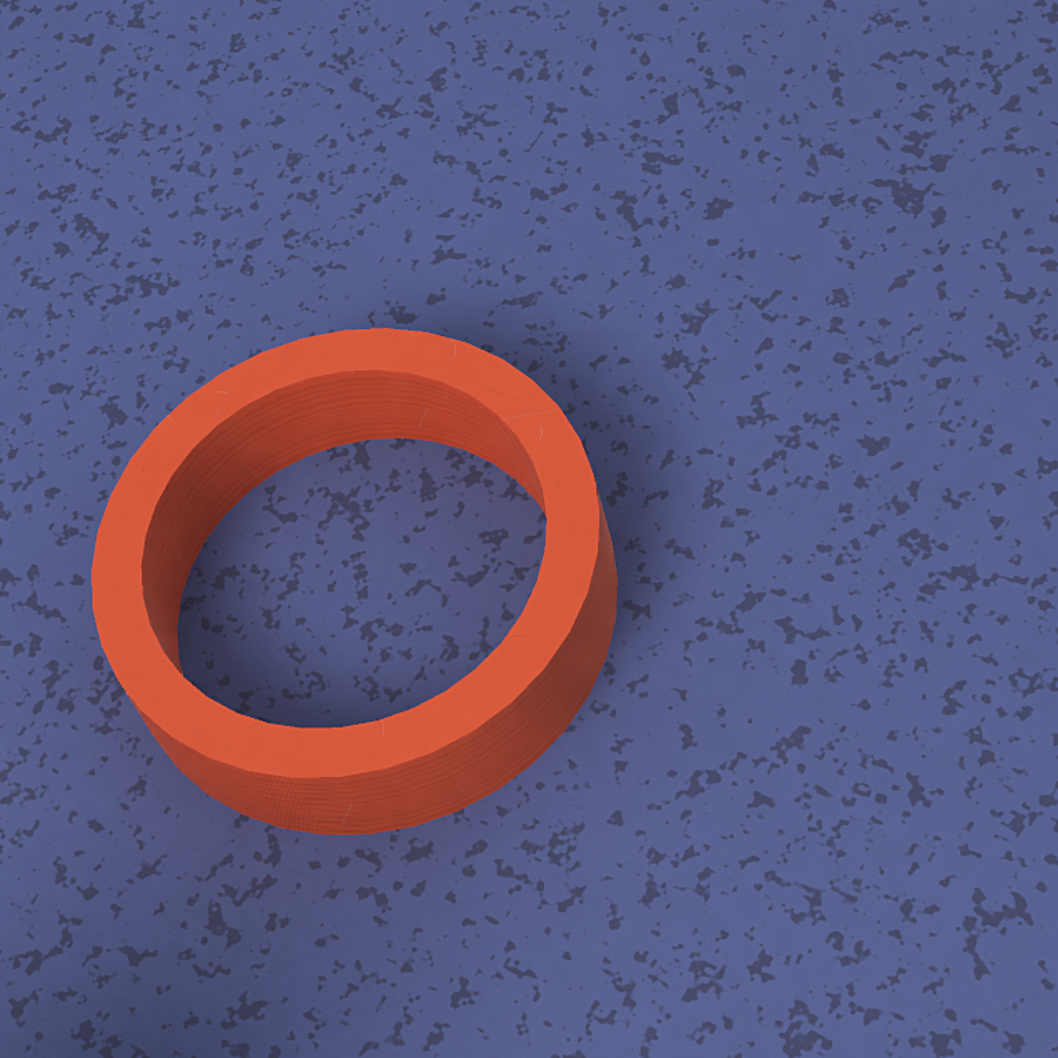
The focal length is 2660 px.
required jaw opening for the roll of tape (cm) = 9.3
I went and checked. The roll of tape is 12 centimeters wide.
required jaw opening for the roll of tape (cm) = 12
